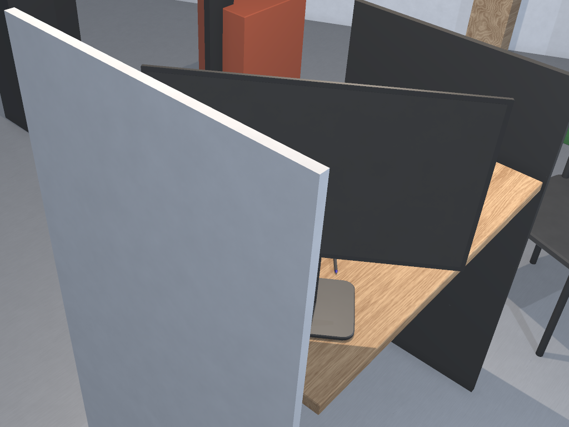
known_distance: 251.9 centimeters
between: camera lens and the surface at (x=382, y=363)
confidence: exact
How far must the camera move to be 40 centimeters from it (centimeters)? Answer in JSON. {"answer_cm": 211.9}
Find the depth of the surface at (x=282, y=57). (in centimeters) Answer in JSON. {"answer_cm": 345.3}
